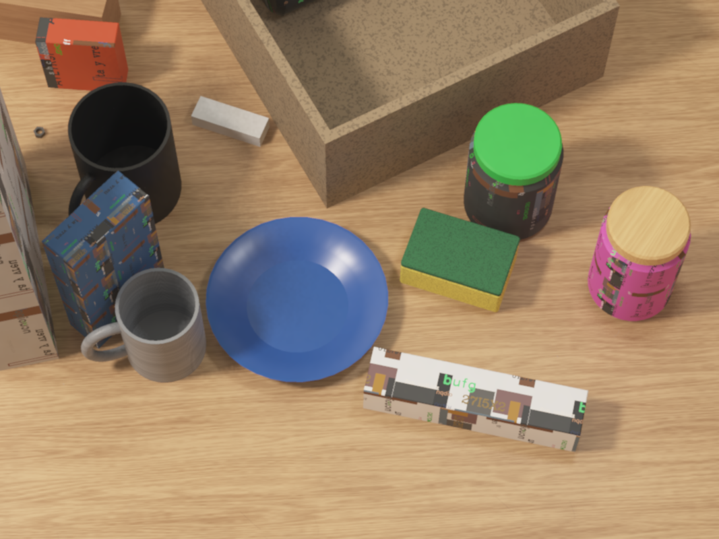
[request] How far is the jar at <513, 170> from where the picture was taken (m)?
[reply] Around 1.56 metres.
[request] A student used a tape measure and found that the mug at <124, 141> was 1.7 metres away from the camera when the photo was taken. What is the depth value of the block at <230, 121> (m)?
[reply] Around 1.71 metres.
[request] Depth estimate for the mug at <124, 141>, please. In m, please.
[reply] 1.7 metres.
